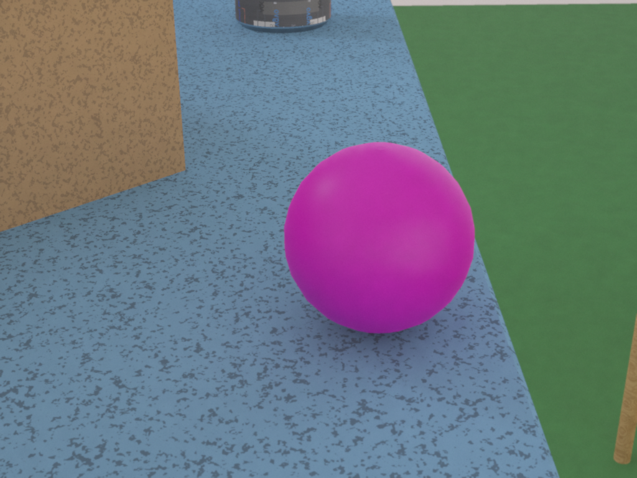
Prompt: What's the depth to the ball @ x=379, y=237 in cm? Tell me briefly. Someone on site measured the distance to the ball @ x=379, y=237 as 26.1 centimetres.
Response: Seen from the camera, the ball @ x=379, y=237 lies at a depth of 26.1 centimetres.

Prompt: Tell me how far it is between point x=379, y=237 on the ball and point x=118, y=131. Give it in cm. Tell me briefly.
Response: The straight-line distance between point x=379, y=237 on the ball and point x=118, y=131 is 16.8 centimetres.

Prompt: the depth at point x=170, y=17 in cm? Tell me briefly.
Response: The depth of point x=170, y=17 is 39 centimetres.

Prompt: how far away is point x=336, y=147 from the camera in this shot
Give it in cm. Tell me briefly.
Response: The camera sees point x=336, y=147 at a depth of 44.5 centimetres.

